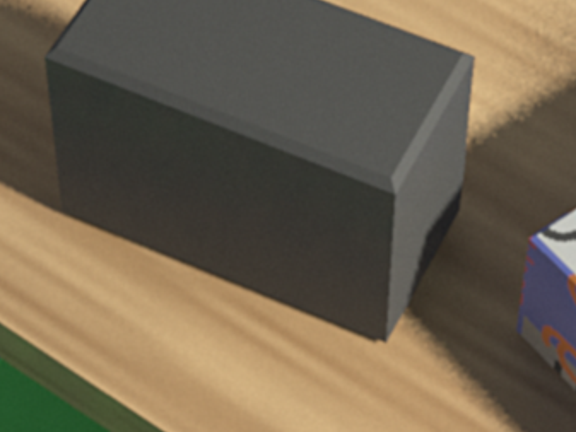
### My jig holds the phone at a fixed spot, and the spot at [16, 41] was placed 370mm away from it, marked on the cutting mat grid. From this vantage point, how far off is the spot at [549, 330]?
about 332mm

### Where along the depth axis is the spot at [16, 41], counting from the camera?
370mm

